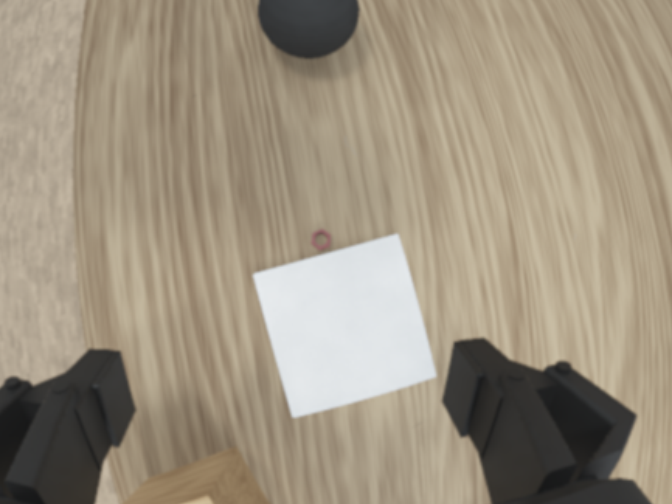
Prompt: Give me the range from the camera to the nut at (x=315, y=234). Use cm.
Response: 21 cm

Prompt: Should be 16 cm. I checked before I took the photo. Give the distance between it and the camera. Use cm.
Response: 16 cm

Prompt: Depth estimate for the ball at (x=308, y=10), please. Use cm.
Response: 13 cm

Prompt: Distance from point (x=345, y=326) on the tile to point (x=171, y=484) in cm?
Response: 9 cm

